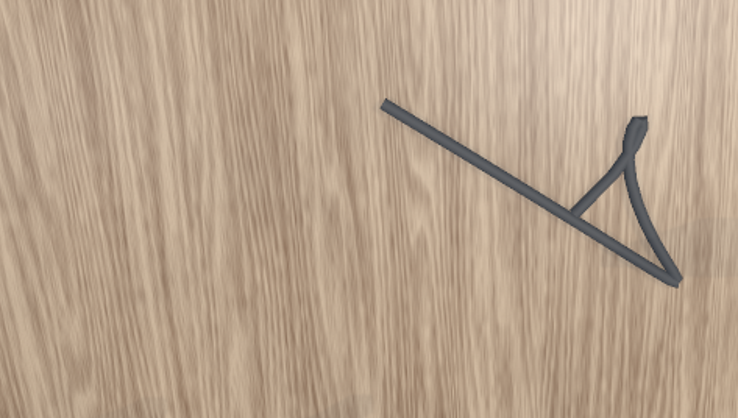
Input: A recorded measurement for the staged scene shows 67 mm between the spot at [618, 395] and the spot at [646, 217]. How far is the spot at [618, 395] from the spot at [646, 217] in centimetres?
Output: A straight line from the spot at [618, 395] to the spot at [646, 217] would be 6.7 cm long.
